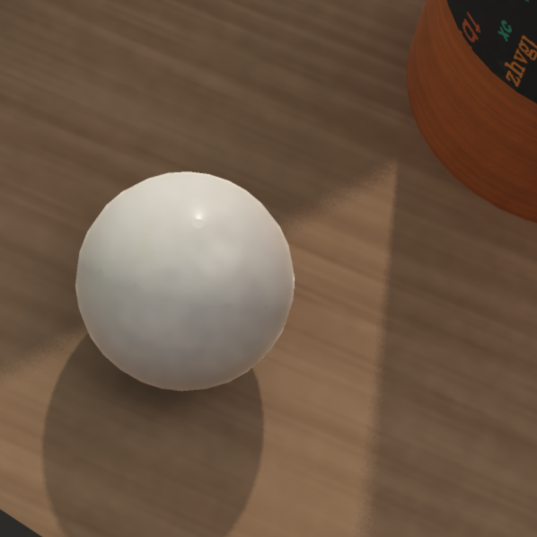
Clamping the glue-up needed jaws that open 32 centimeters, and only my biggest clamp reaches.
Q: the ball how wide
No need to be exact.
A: About 4 centimeters.
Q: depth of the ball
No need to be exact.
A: 45 centimeters, roughly.
